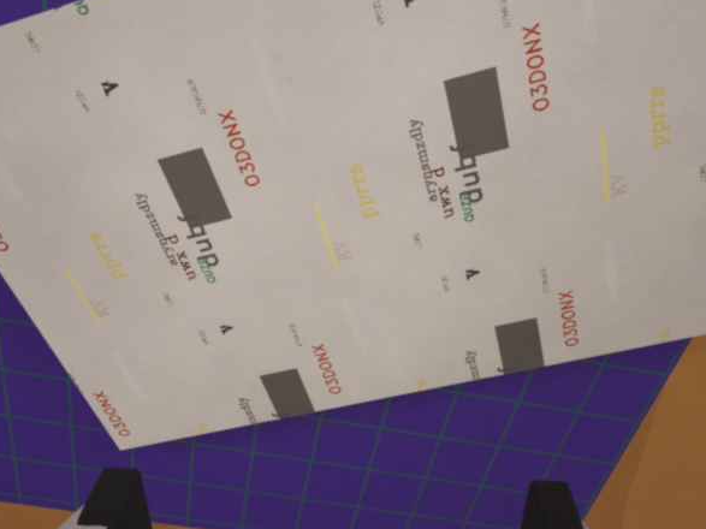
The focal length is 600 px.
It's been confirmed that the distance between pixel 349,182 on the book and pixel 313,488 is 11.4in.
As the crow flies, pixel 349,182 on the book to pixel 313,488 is 11.4in.
